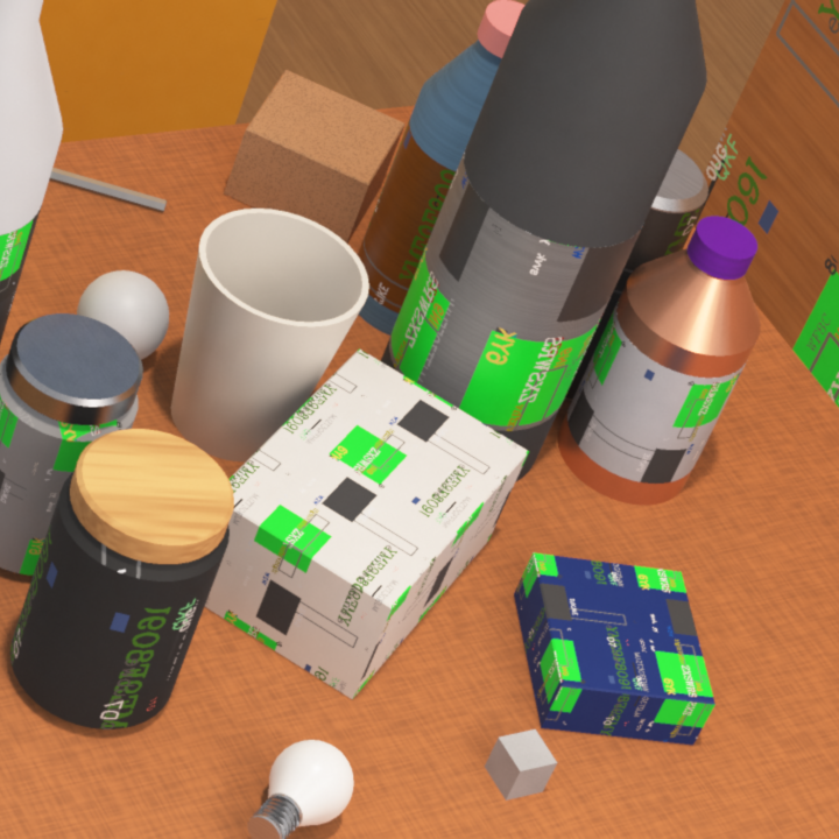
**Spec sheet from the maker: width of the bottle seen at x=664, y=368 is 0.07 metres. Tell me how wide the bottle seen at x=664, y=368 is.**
The physical width of the bottle seen at x=664, y=368 comes out to 0.07 metres.

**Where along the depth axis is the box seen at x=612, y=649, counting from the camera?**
The range from the camera to the box seen at x=612, y=649 is 1.52 metres.

